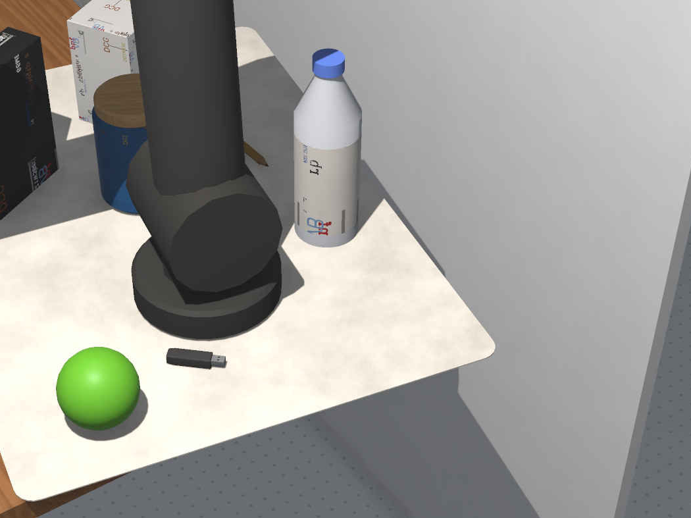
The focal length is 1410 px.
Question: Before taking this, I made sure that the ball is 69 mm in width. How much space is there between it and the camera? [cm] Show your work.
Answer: True size = 6.9 cm (given)
Opposite edges: (56, 388), (139, 388)
Size in pixels = 139 - 56 = 83 px
Depth = focal length * true size / size in pixels = 1410 * 6.9 / 83 = 117.2 cm
